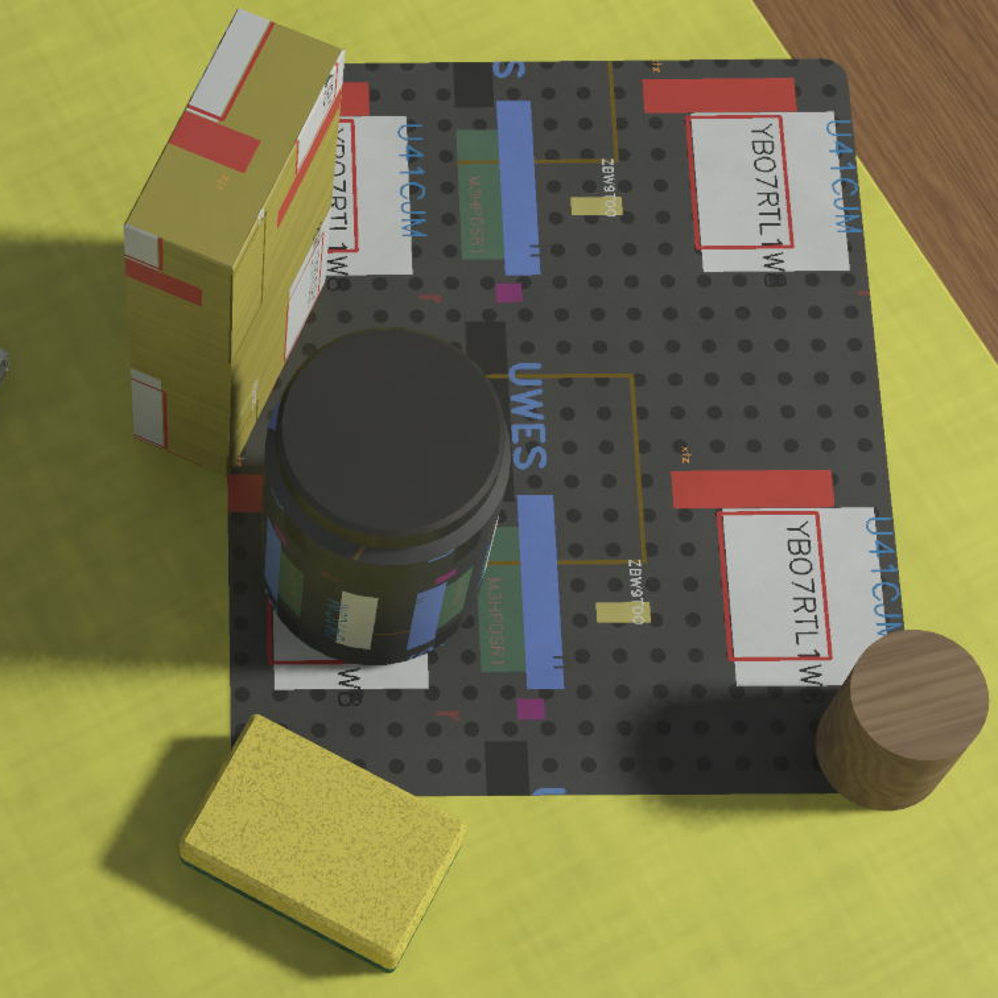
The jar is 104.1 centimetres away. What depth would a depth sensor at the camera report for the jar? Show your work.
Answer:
Depth = 104.1 cm (your figure)
No estimate is needed, so the answer is 104.1 cm.
